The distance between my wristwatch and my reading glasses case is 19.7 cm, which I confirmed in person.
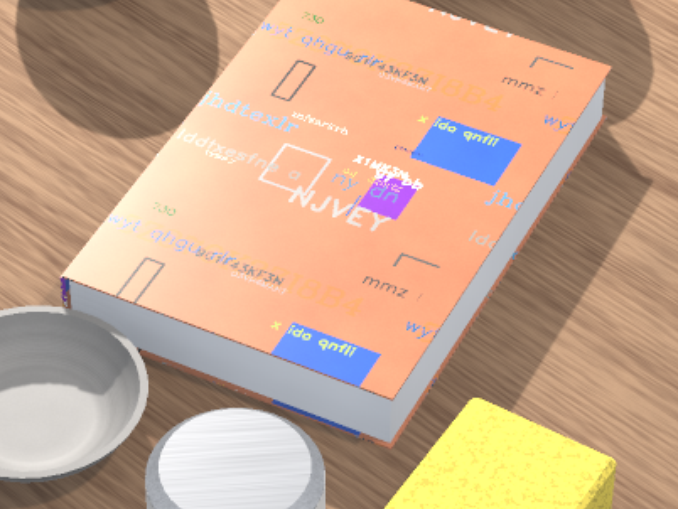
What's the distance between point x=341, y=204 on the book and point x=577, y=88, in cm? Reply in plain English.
From point x=341, y=204 on the book to point x=577, y=88 it is 11.2 centimetres.
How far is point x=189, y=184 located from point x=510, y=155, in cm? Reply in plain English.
Measured point to point, point x=189, y=184 and point x=510, y=155 are 12.1 centimetres apart.
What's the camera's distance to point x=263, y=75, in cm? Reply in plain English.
Relative to the camera, point x=263, y=75 sits at a depth of 115.4 centimetres.
